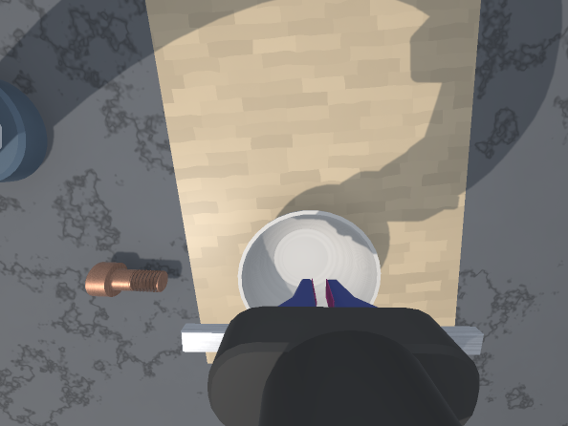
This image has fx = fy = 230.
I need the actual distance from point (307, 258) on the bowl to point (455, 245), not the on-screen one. 15 centimeters.
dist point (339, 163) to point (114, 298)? 26.6 centimeters.
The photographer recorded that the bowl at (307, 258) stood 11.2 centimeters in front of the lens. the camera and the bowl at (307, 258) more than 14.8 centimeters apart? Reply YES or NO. NO.
